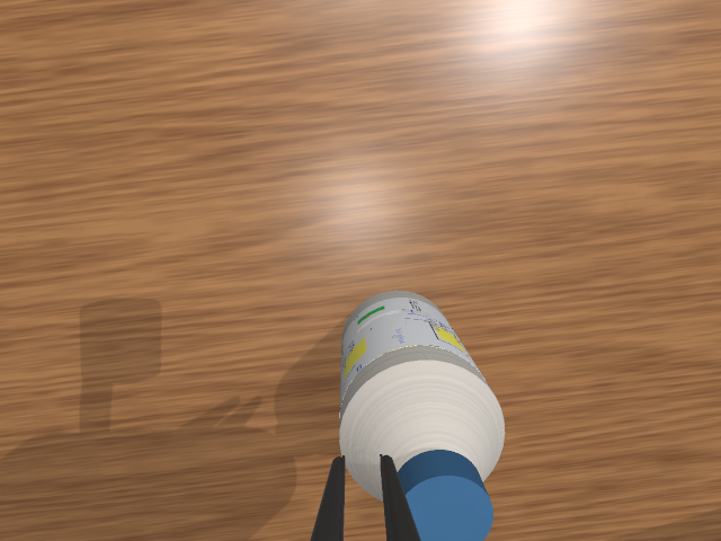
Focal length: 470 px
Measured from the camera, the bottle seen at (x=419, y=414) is 6.5 in away.
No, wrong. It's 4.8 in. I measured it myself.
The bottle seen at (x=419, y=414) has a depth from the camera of 4.8 in.
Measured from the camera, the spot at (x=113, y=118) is 7.3 in away.
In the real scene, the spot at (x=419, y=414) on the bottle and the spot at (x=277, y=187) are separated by 4.4 in, point to point.
